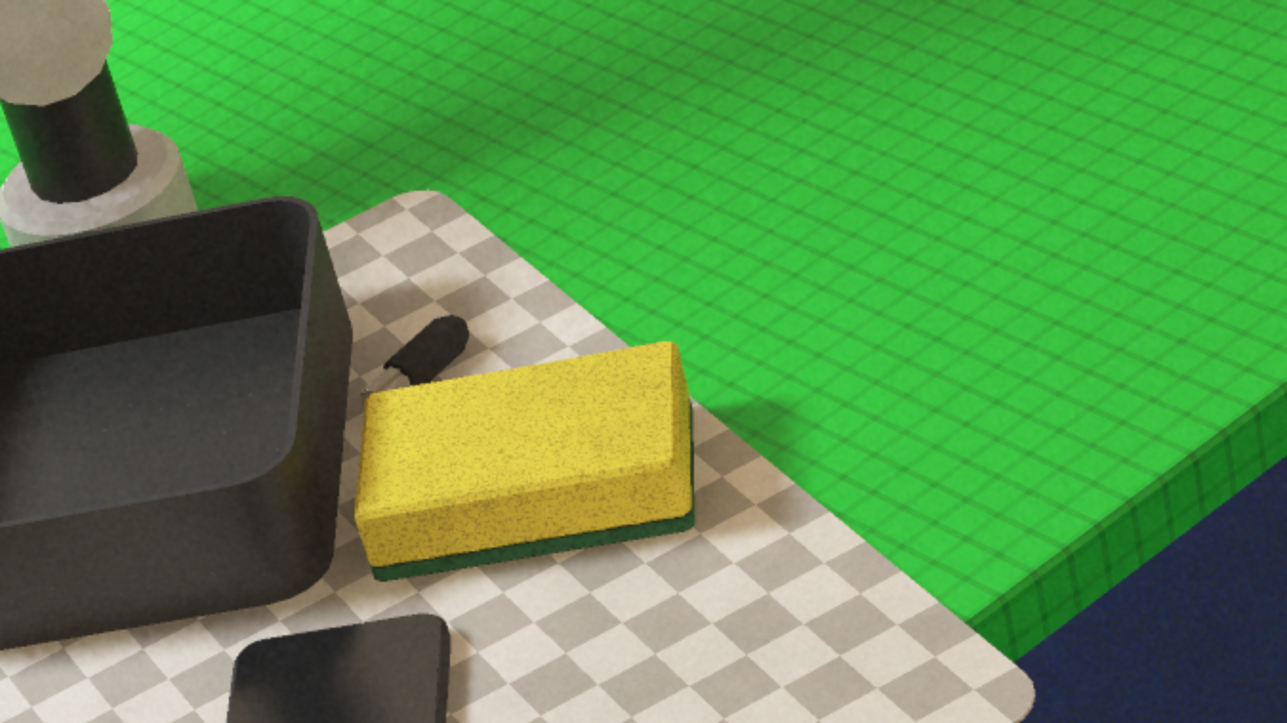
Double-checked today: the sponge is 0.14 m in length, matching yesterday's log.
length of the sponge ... 0.14 m
